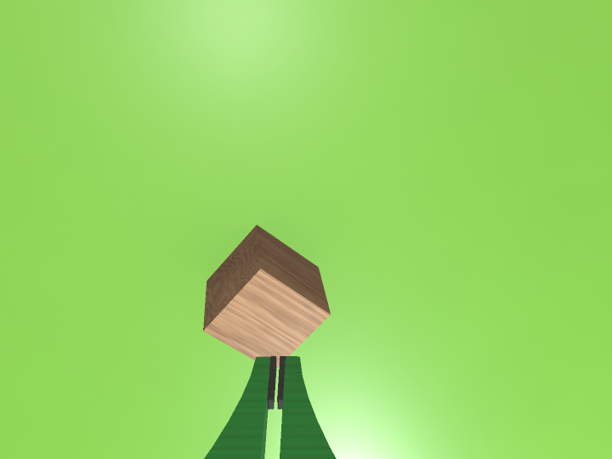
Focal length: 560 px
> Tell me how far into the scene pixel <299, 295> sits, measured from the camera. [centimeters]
21.2 cm
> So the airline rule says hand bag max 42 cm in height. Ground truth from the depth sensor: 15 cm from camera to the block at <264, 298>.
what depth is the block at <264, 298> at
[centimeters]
15 cm
